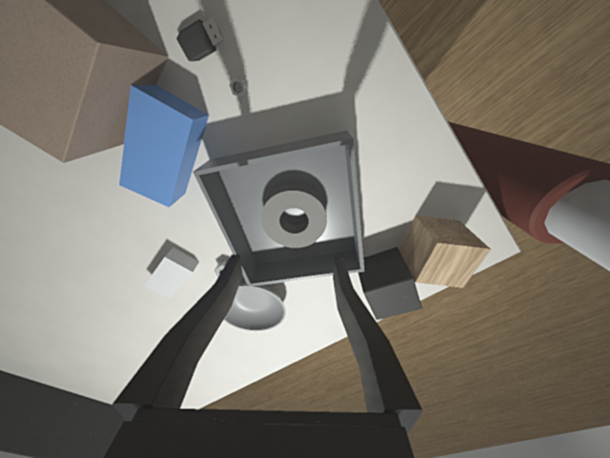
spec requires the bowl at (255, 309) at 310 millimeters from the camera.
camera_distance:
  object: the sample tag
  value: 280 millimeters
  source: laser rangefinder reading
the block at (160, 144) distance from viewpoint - 187 millimeters
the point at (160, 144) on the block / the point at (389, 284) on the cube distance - 257 millimeters
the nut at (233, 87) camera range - 190 millimeters
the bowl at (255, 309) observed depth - 349 millimeters
